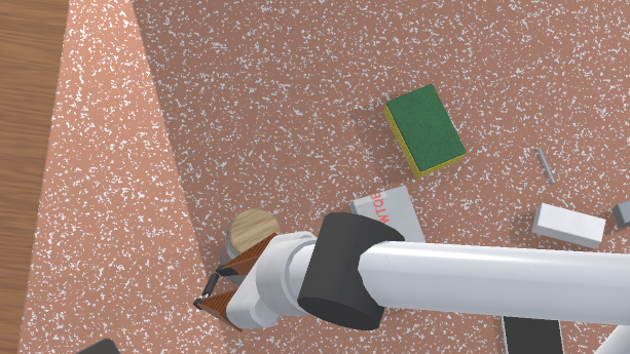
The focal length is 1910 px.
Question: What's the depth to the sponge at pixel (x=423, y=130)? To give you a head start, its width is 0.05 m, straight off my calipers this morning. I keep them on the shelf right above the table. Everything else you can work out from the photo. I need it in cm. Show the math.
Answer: Actual size = 5.0 cm (given)
Edges: (399, 143), (449, 118)
Size in pixels = sqrt((449 - 399)^2 + (143 - 118)^2) = 56 px
Depth = focal length * actual size / size in pixels = 1910 * 5.0 / 56 = 170.5 cm
